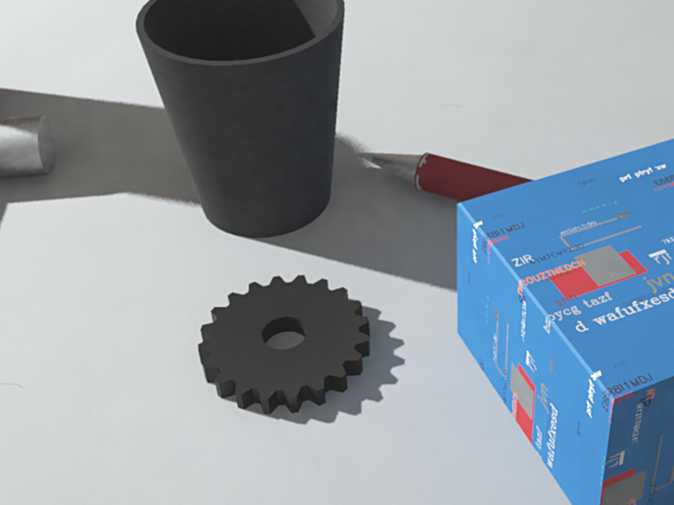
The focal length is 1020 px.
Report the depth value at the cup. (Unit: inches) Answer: 14.7 in
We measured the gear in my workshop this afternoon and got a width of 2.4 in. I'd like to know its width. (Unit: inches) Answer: 2.4 in
